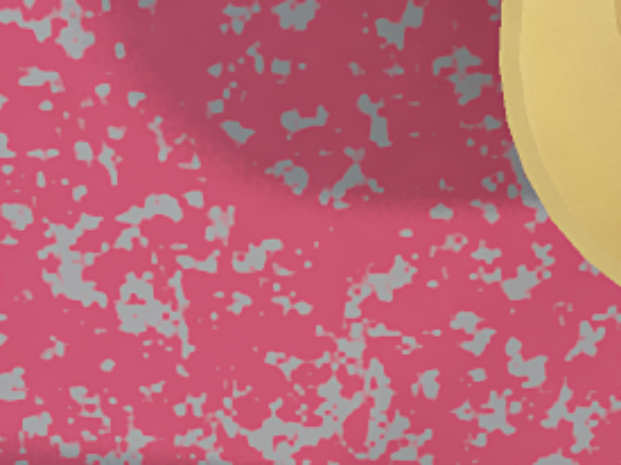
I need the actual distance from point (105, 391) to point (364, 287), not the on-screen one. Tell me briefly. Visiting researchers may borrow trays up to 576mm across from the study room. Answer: My estimate is 60mm.
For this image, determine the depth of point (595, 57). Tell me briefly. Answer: 199mm, roughly.
